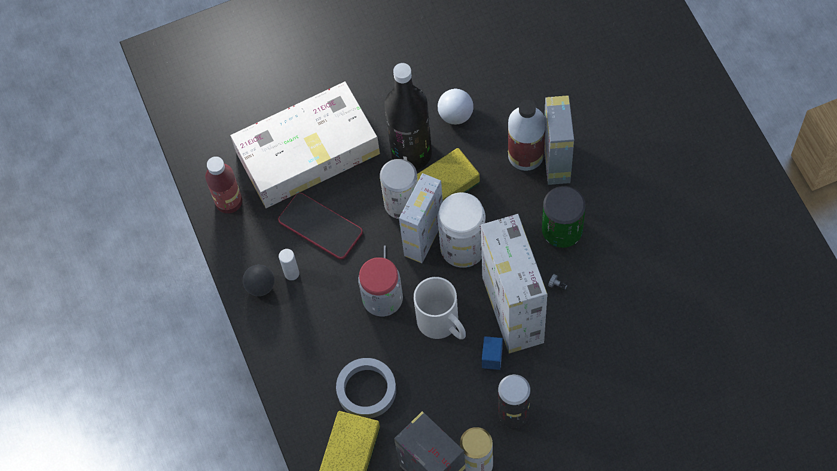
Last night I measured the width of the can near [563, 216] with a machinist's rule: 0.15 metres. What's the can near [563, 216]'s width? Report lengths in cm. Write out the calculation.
Real span ≈ 15.0 cm, as given
Answer: 15.0 cm
